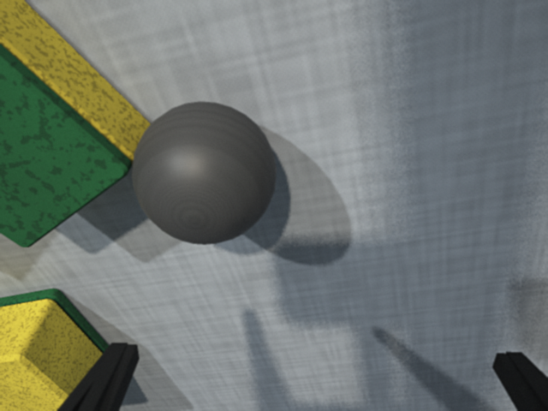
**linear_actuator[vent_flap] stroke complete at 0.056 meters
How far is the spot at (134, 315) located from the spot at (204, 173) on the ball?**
0.141 meters

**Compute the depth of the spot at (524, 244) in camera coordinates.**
0.189 meters

